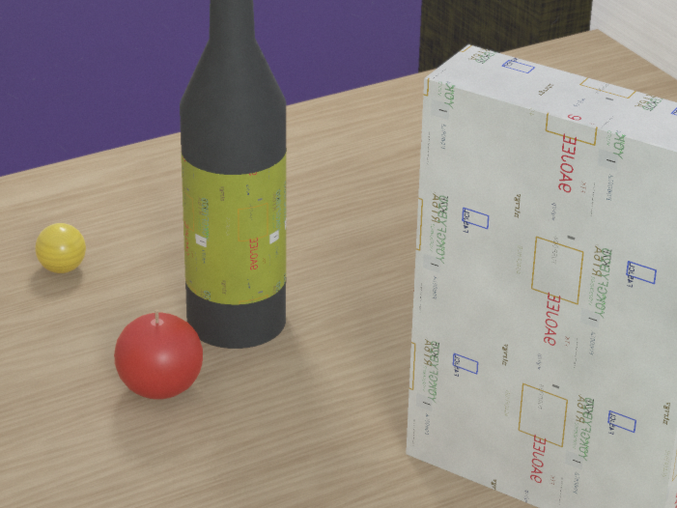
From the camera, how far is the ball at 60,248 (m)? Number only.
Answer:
1.406
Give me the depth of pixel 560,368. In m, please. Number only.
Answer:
1.136
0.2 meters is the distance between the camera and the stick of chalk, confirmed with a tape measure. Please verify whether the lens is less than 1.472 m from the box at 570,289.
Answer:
Yes.
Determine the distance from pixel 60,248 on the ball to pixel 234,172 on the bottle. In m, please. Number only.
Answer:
0.207
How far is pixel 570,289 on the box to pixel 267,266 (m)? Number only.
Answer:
0.29
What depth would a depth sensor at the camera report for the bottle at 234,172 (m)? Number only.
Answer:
1.267
